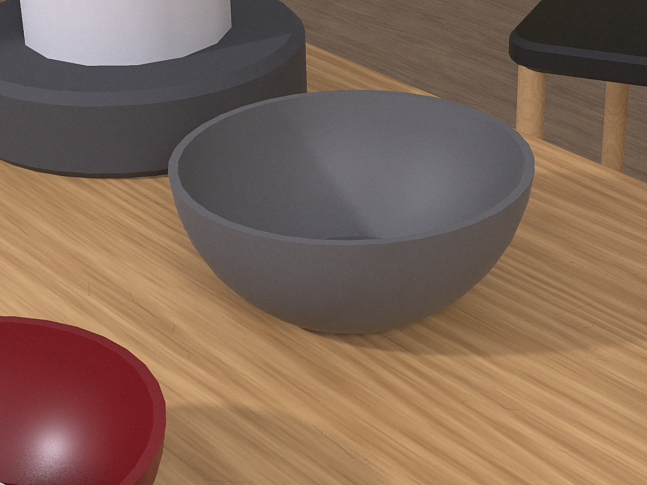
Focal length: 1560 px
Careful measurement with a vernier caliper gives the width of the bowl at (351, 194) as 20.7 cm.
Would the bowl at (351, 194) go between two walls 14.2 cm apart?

no

